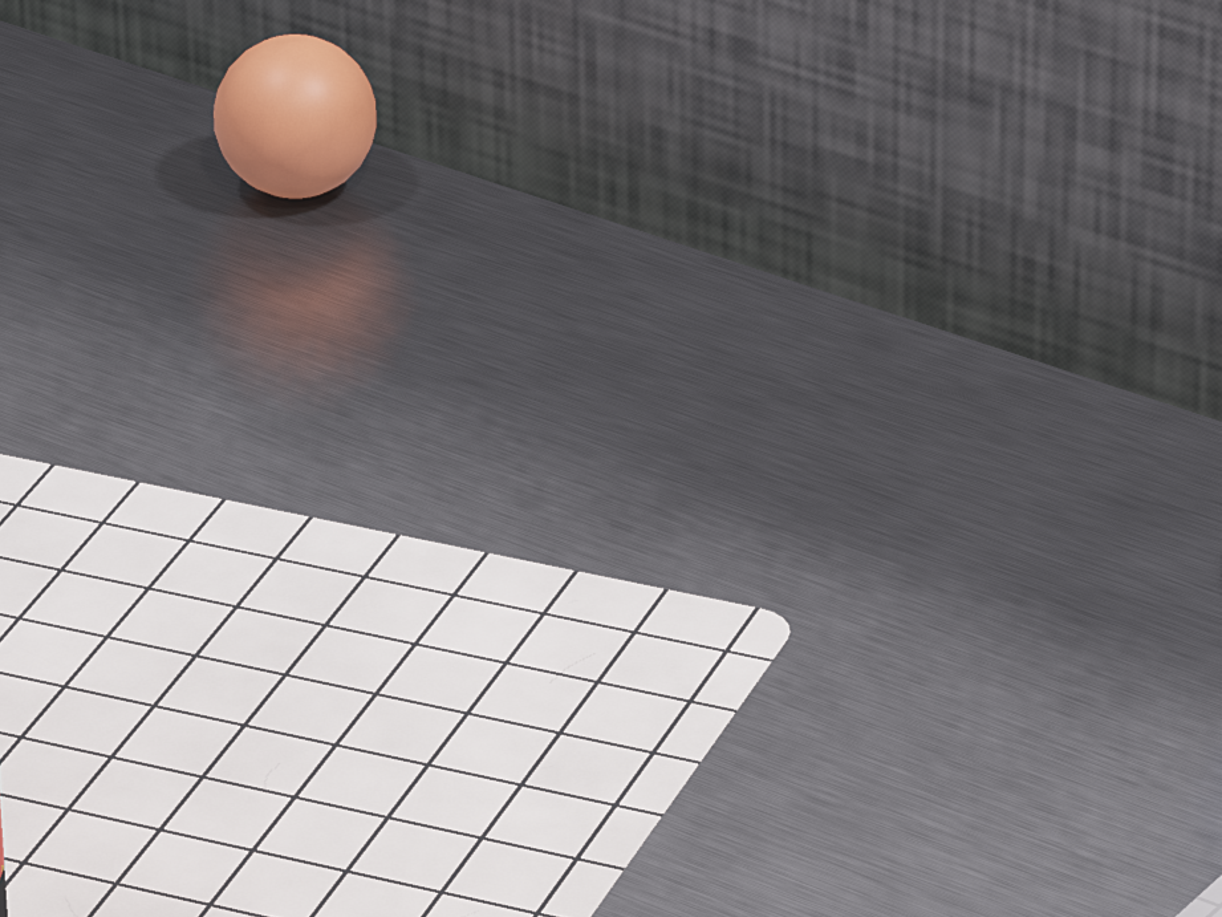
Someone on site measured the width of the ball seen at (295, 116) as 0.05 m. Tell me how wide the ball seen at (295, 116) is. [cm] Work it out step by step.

Actual span ≈ 5.0 cm (as stated)
There's nothing to calculate: the width is 5.0 cm.
